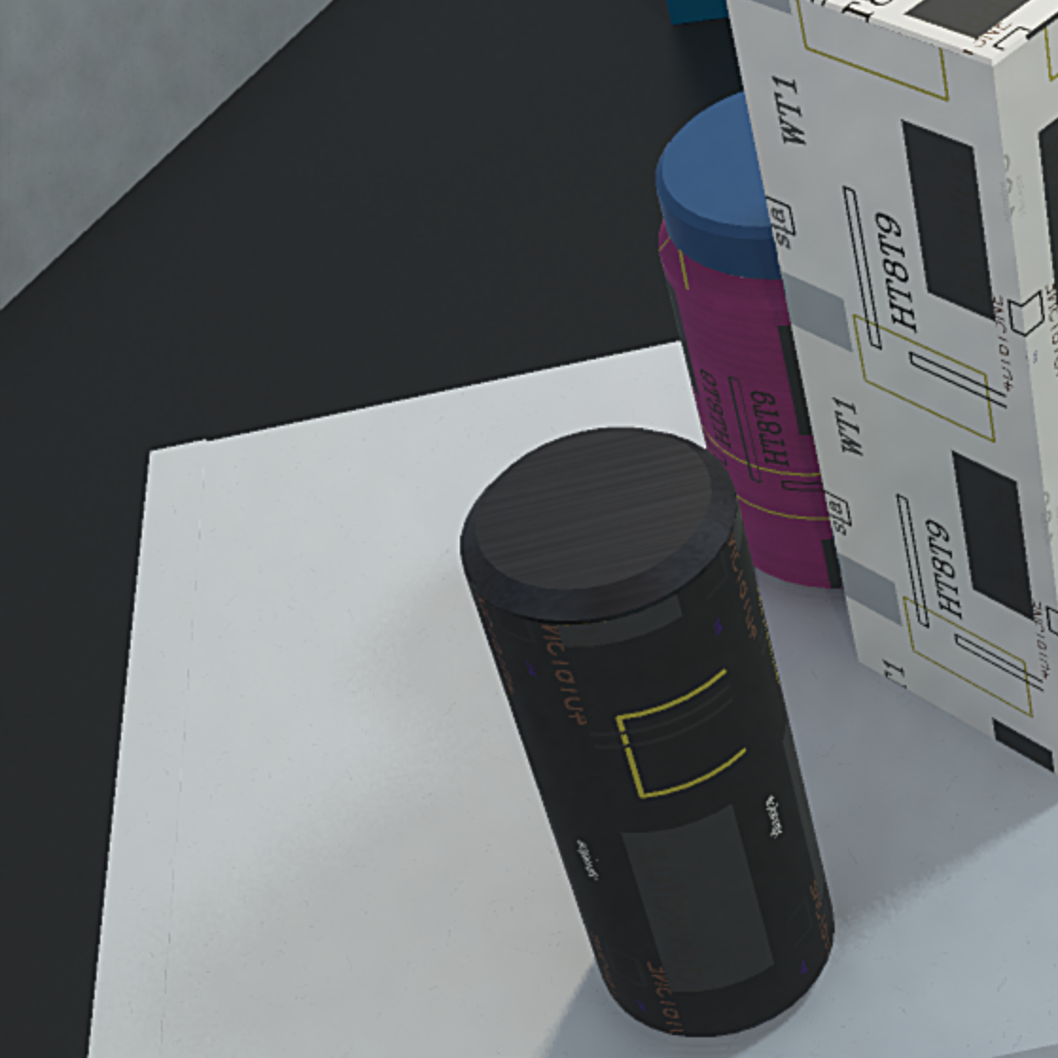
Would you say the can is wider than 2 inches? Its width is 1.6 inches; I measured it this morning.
No
